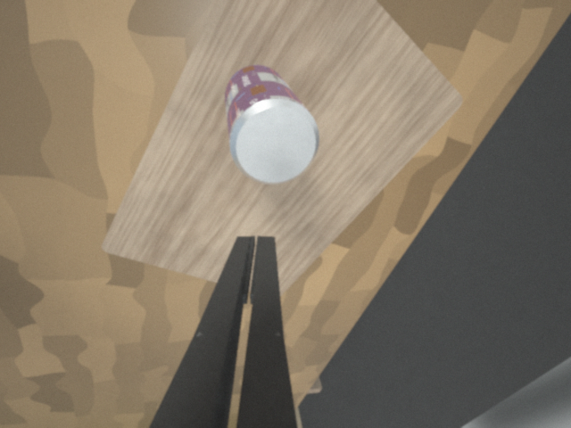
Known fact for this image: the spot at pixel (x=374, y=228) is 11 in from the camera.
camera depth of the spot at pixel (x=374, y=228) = 11 in
